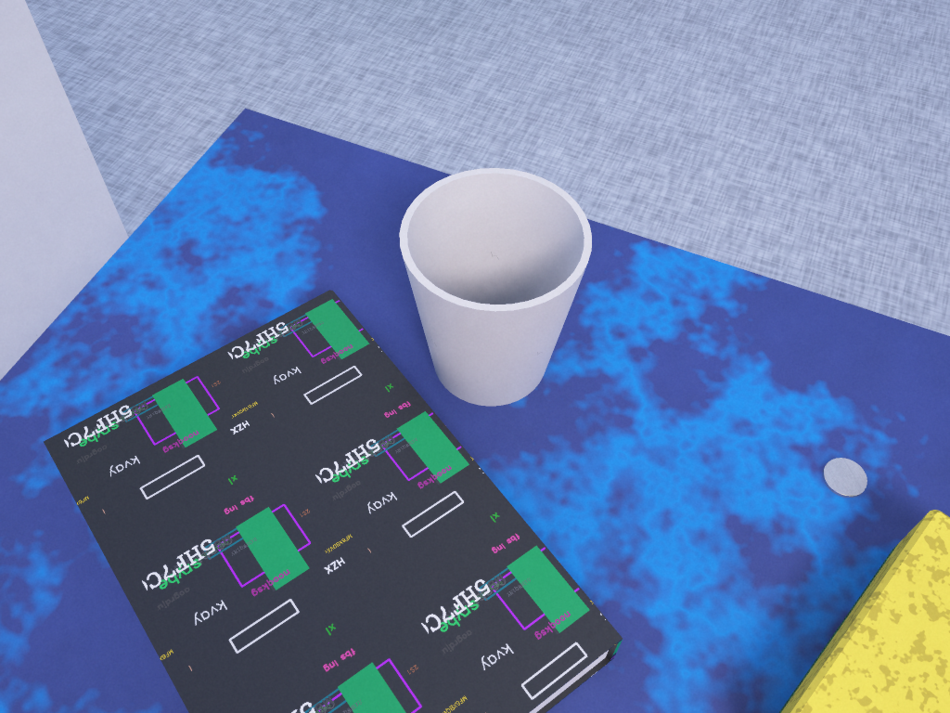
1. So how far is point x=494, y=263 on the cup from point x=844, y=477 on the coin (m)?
0.174m
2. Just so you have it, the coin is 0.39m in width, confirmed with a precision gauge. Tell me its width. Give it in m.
Roughly 0.018m. The 0.39m figure must have the wrong number or unit.
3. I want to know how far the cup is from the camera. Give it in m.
0.402m
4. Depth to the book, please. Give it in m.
0.337m
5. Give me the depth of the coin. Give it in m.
0.379m
